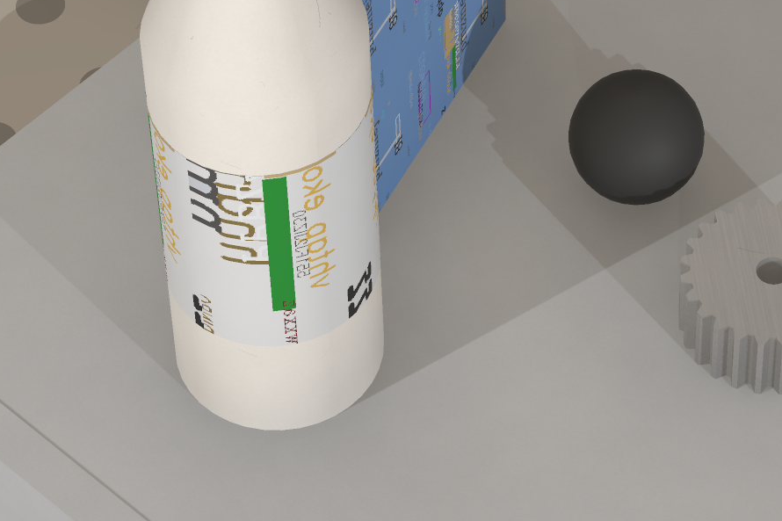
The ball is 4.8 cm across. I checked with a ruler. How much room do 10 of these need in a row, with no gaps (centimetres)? Going by the figure you gave, it's 48 cm.
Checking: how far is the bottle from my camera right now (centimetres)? Depth: 132.6 cm.
